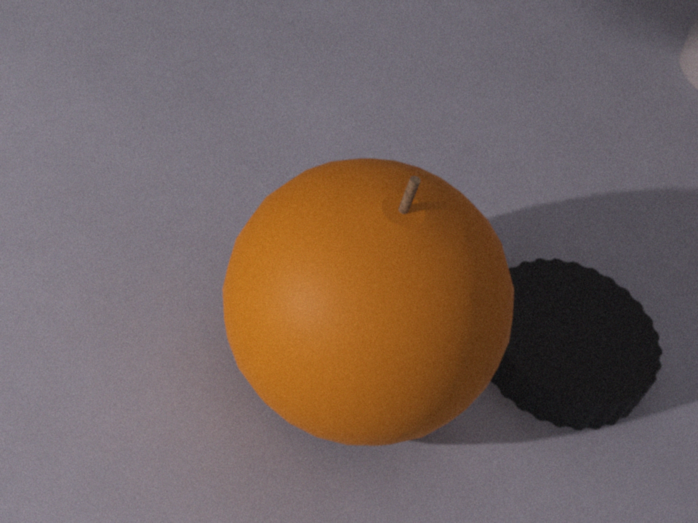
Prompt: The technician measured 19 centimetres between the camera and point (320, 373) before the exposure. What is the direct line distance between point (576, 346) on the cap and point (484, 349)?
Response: 5.1 centimetres.

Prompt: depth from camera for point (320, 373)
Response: 19 centimetres.

